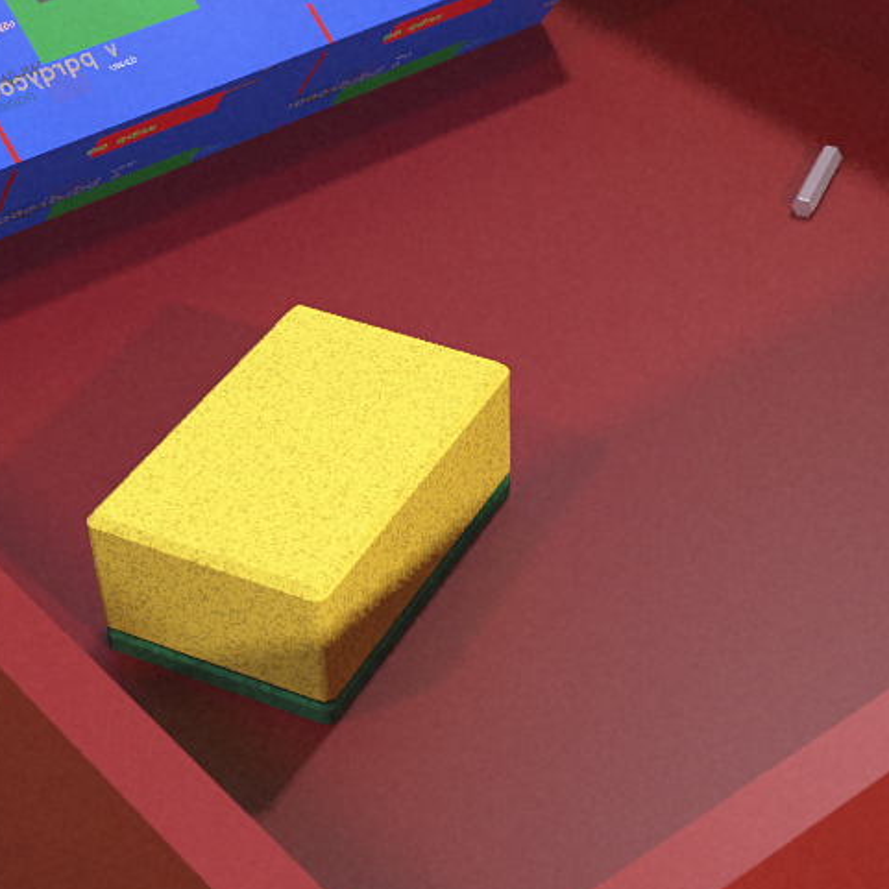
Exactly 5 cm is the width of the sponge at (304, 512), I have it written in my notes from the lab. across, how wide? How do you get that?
True size: about 5.0 cm, as given
Answer: 5.0 cm
